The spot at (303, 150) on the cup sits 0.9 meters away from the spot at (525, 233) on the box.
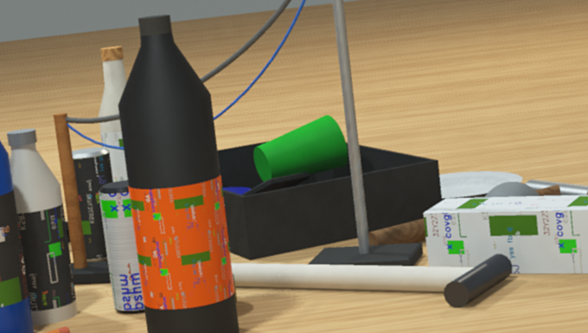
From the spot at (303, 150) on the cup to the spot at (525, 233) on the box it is 0.9 meters.
